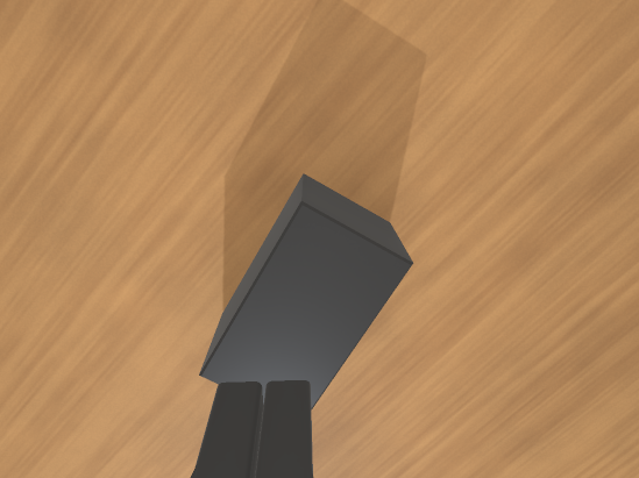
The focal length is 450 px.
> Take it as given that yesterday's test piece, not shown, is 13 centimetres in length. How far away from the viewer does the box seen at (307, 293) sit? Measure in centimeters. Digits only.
14
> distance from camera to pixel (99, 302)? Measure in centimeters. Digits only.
18.7
